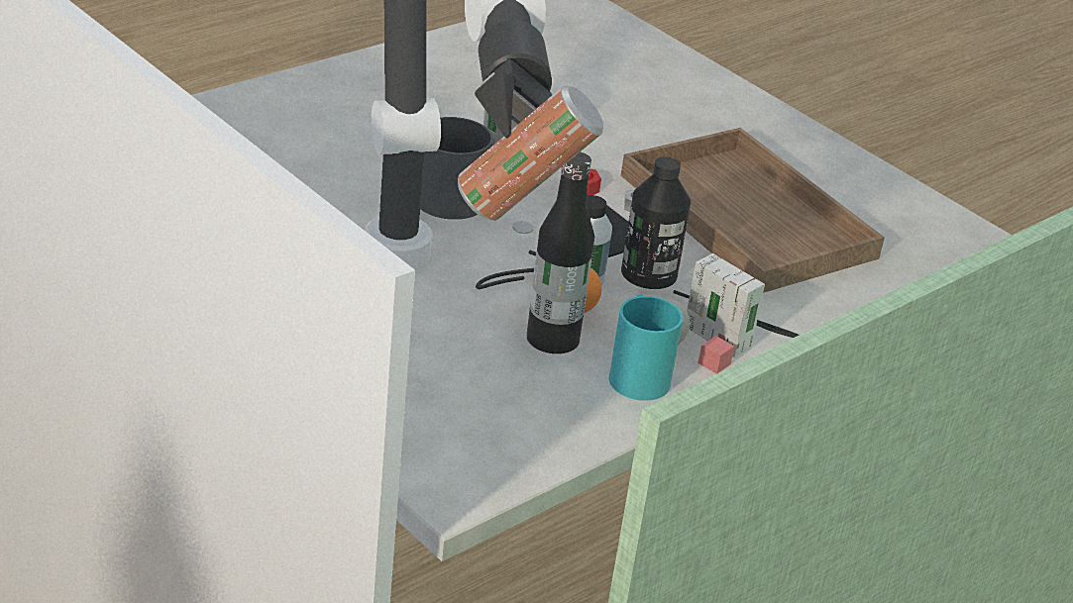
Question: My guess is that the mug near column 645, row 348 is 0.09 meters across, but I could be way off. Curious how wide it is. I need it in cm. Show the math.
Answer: Distance from the camera ≈ 187.5 cm
Endpoints: (614, 342), (676, 353)
Apparent size = √((676 − 614)² + (353 − 342)²) = 63 px
Focal length ≈ 1770 px
Actual size = distance from the camera × apparent size / focal length = 187.5 × 63 / 1770 = 6.7 cm
